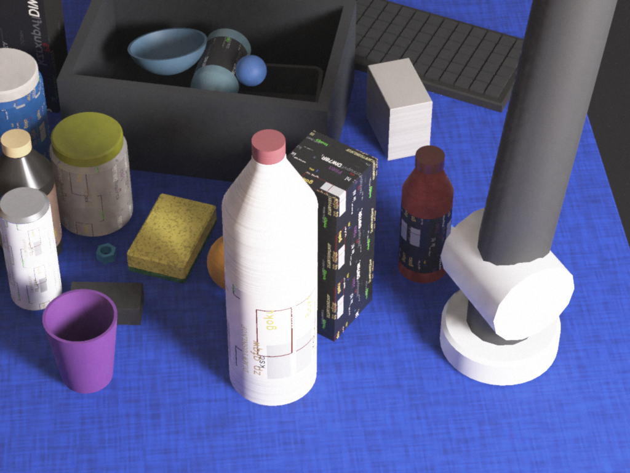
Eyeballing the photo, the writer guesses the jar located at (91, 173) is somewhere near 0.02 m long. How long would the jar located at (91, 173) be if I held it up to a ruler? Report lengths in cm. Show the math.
Distance from the camera ≈ 187.3 cm
Opposite edges: (83, 113), (99, 235)
Size in the image = √((99 - 83)² + (235 - 113)²) = 123 px
Focal length ≈ 1740 px
Actual size = distance from the camera × size in the image / focal length = 187.3 × 123 / 1740 = 13.2 cm
